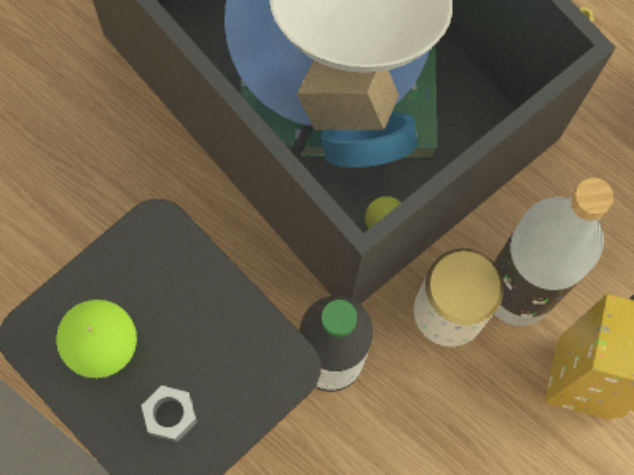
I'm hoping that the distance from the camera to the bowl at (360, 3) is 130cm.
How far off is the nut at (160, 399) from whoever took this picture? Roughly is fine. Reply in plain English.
I'd say 93cm.

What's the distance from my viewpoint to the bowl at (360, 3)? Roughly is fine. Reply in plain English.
Somewhere near 113cm.

